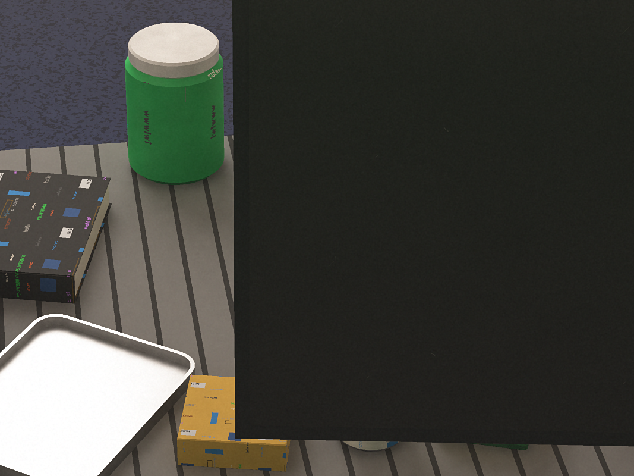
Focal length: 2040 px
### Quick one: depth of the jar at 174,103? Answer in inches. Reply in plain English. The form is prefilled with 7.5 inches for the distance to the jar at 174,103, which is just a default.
Measured from the camera, the jar at 174,103 is 68.4 inches away.

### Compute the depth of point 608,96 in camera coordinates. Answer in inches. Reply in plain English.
The scene depth at point 608,96 is 44.7 inches.

